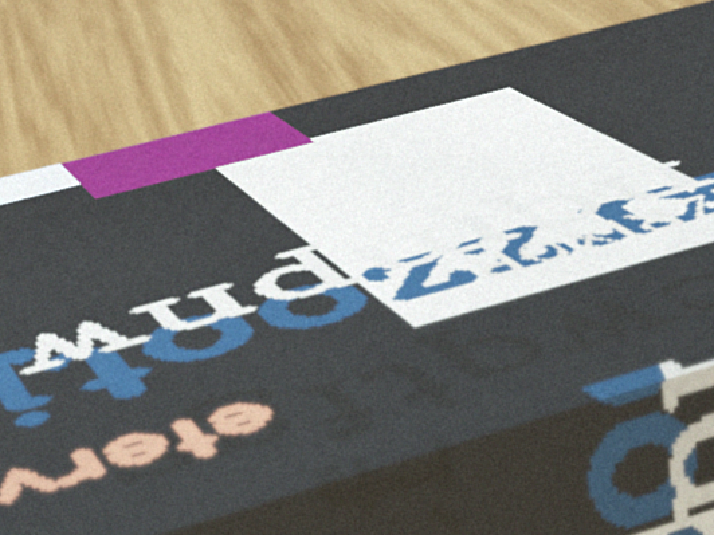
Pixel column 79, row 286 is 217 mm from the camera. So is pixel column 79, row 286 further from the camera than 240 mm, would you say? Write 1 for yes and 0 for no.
0

